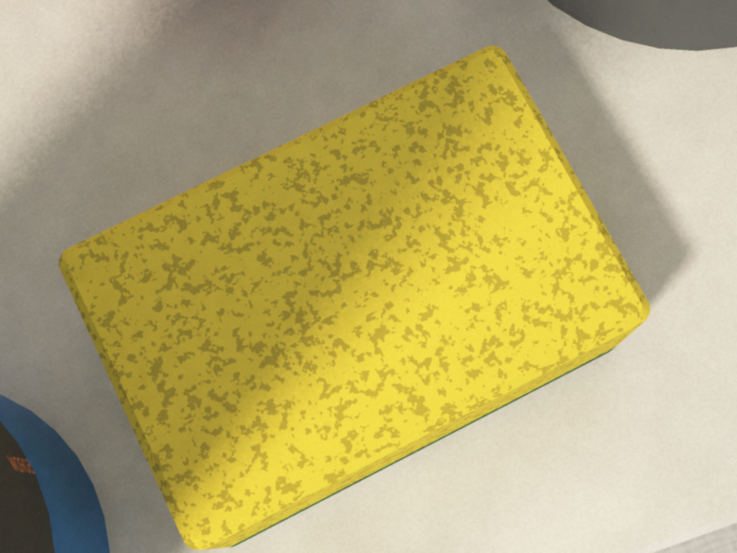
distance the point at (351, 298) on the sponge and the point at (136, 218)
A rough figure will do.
Roughly 2 inches.
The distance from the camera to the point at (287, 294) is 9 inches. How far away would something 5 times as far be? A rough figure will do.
45 inches.
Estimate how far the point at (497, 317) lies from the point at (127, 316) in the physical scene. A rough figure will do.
Roughly 3 inches.
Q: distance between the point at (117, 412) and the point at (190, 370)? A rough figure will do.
Roughly 2 inches.
